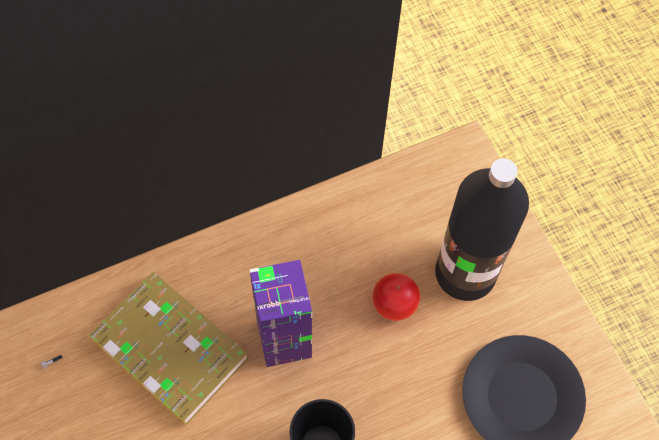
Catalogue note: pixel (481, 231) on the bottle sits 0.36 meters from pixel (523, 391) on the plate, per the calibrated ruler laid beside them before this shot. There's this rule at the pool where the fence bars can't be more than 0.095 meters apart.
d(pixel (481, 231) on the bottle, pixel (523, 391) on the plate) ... 0.36 meters.
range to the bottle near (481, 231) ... 1.56 meters.
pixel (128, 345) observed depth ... 1.76 meters.
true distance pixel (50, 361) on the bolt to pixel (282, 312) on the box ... 0.48 meters.
